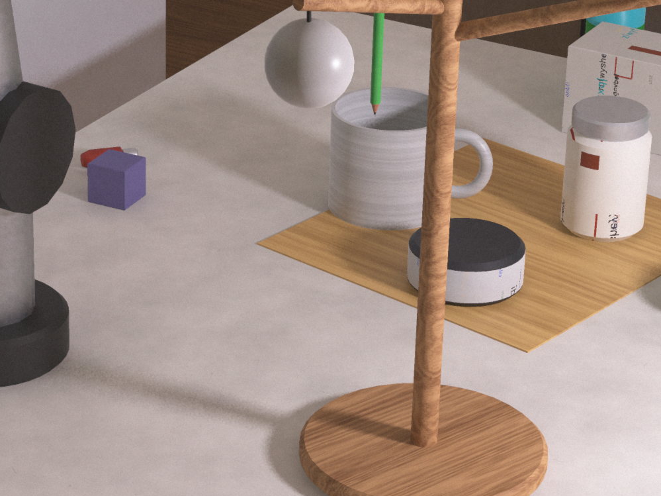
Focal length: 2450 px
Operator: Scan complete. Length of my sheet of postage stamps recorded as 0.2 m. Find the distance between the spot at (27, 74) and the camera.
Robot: 2.24 m
